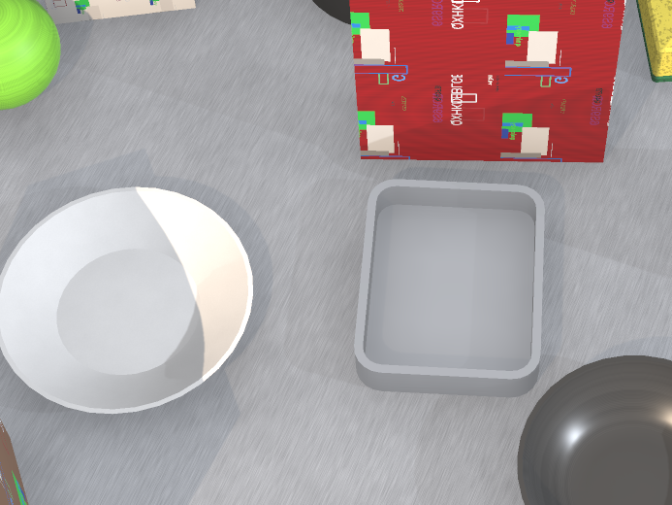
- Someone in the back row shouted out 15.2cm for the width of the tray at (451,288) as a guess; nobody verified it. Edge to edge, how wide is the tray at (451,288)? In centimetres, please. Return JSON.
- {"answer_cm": 11.2}
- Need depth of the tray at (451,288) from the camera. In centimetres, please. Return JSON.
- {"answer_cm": 108}
